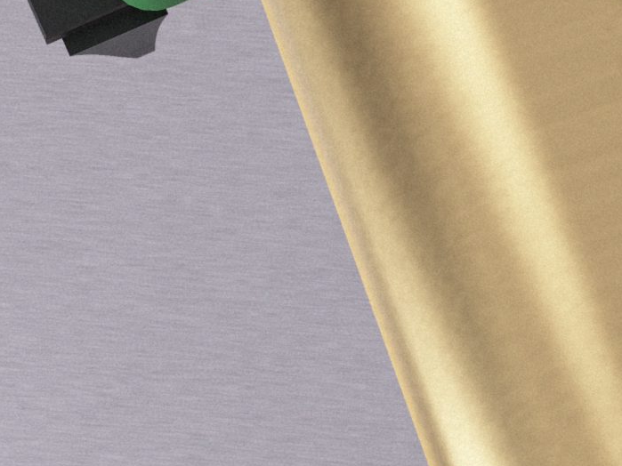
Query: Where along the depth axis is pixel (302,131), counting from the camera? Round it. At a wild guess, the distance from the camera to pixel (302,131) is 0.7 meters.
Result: The z-distance from the camera to pixel (302,131) is 1.93 meters.
